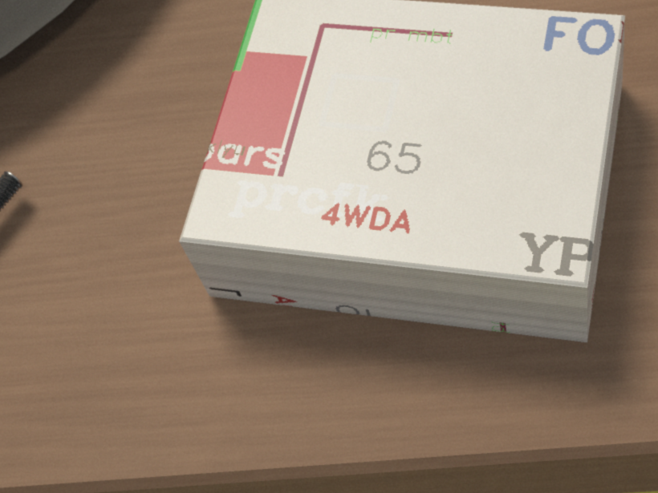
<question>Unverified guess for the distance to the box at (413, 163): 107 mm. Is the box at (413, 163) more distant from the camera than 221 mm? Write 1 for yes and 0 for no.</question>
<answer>1</answer>
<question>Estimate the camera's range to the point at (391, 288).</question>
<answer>Depth: 282 mm.</answer>
